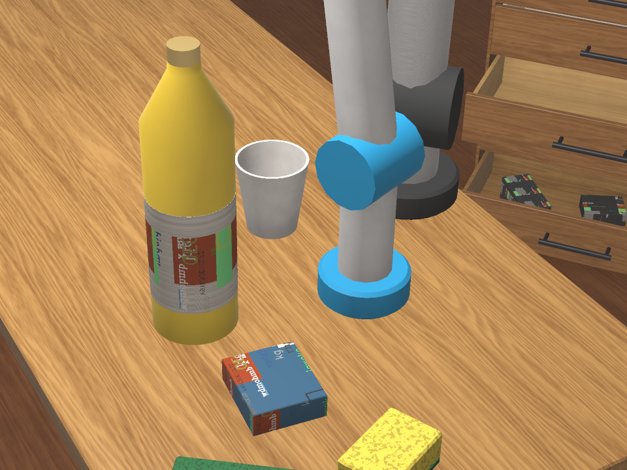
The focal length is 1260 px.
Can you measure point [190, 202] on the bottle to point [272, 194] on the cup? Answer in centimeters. 21.8 cm
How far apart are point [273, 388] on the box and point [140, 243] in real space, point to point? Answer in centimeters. 30.8 cm
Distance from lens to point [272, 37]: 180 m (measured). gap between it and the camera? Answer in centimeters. I think there's been a mix-up: it looks like 182.7 cm, not 180 m.
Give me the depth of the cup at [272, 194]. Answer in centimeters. 136.5 cm
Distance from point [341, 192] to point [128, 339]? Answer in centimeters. 26.1 cm
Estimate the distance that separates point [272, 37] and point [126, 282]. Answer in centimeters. 61 cm
